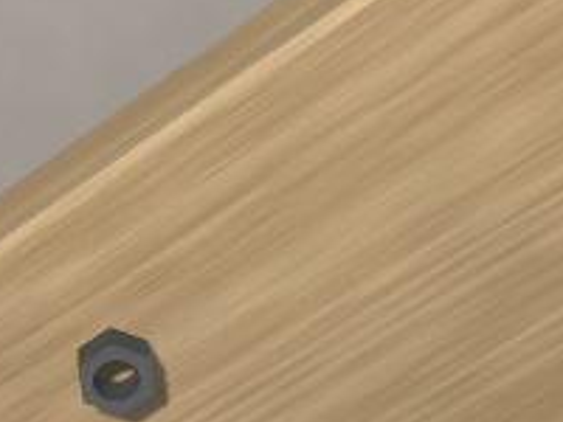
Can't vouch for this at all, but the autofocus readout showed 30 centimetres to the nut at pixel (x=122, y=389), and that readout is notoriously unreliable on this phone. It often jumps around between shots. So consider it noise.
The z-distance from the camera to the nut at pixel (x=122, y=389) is 23.2 centimetres.
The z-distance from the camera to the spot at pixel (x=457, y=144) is 22.7 centimetres.
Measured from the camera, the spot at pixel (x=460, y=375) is 24.6 centimetres away.
